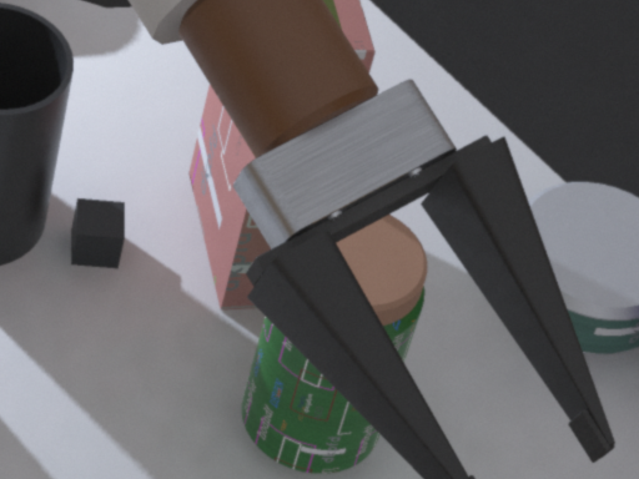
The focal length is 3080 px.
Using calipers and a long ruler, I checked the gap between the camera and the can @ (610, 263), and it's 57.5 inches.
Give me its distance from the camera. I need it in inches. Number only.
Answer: 57.5
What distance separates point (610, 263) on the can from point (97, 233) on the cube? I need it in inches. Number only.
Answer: 9.6
